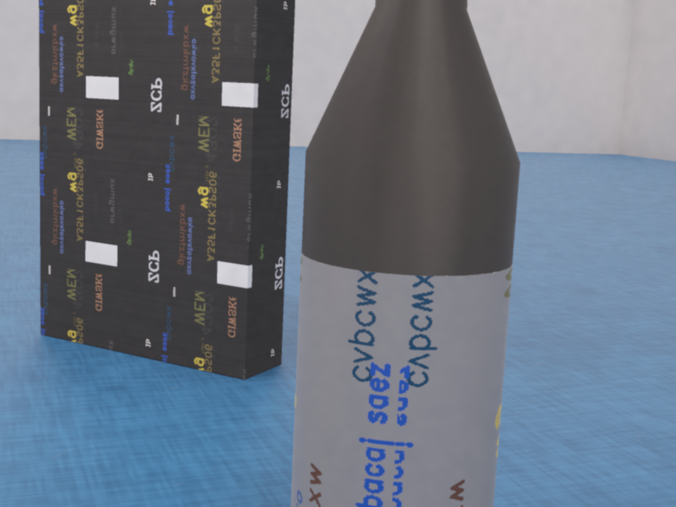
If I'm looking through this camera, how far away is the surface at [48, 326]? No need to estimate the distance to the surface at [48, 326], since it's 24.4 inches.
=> 24.4 inches
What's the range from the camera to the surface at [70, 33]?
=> 22.8 inches
